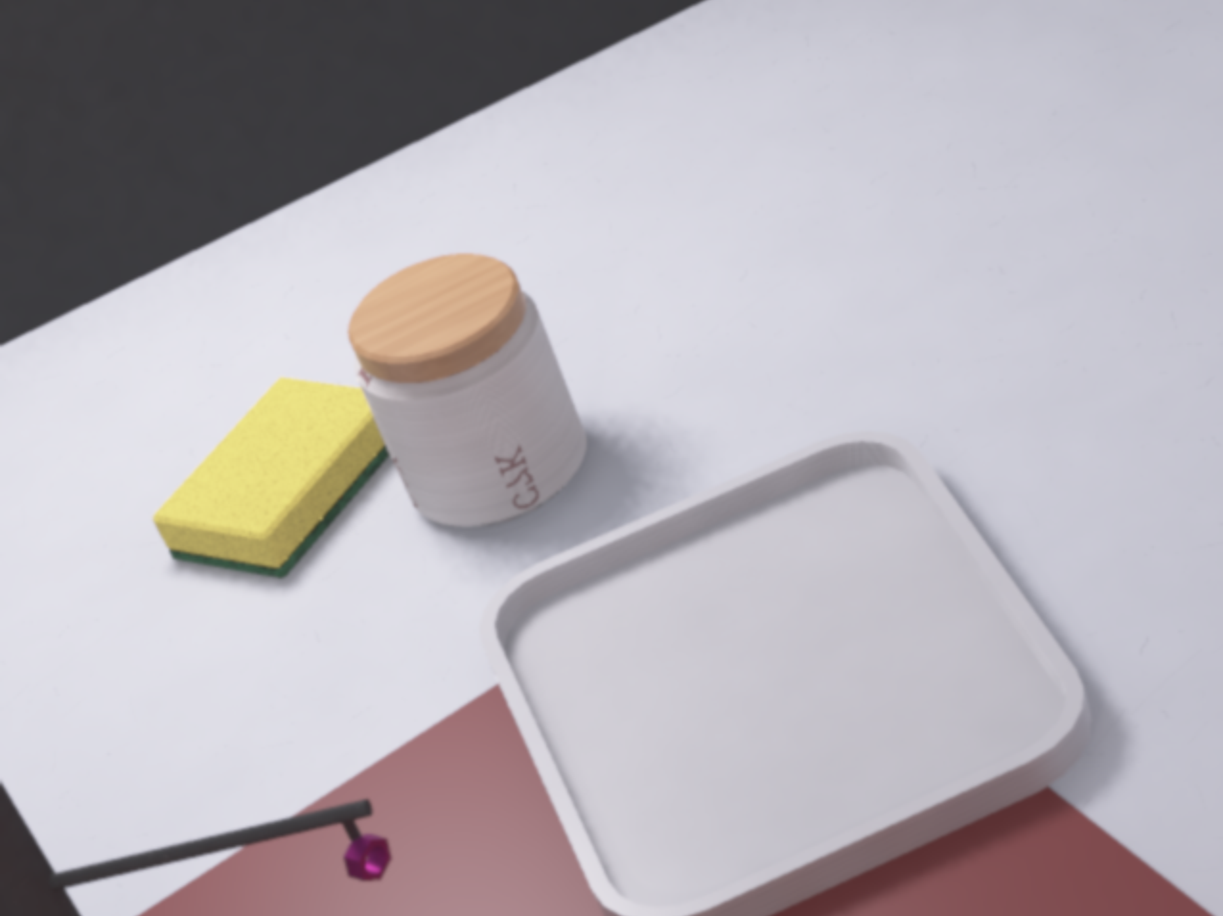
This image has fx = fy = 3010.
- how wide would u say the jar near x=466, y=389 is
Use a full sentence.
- The physical width of the jar near x=466, y=389 comes out to 0.08 m.
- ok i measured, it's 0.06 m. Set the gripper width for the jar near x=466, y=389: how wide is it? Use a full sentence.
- Width-wise, the jar near x=466, y=389 comes in at 0.06 m.
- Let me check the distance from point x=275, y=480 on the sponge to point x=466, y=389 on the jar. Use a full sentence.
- Measured in 3D, the distance from point x=275, y=480 on the sponge to point x=466, y=389 on the jar is 0.09 m.
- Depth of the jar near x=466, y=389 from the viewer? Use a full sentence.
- The camera is separated from the jar near x=466, y=389 by 0.94 m.
